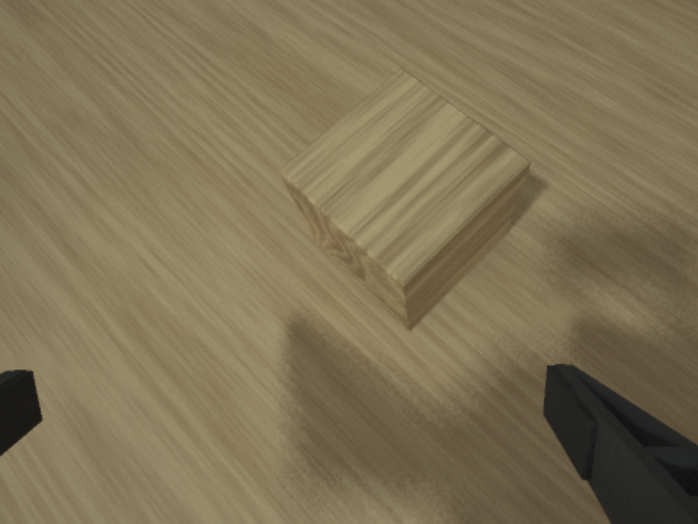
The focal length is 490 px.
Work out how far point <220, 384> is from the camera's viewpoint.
Point <220, 384> sits 18.6 cm from the camera.

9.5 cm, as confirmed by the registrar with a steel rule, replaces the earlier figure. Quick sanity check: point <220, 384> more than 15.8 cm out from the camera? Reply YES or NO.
NO

